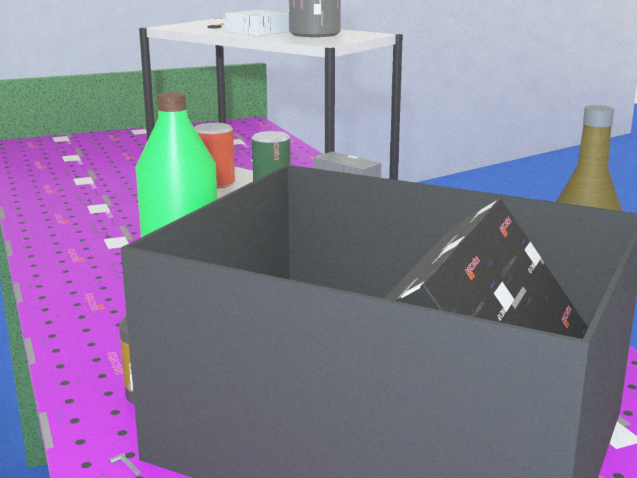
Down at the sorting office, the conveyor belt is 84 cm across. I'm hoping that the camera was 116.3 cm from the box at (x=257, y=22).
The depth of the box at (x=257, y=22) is 140.7 cm.
